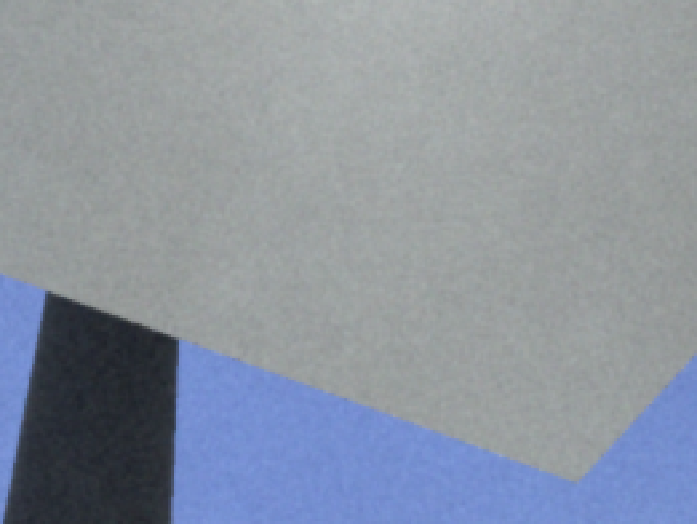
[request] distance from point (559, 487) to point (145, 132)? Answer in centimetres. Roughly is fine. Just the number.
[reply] 161
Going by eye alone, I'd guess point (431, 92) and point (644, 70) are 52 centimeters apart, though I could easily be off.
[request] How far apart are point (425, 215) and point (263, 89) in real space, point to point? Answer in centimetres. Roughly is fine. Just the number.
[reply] 9
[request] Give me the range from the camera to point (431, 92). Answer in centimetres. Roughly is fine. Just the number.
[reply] 47
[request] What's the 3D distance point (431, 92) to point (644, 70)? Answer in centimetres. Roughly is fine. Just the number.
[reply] 8
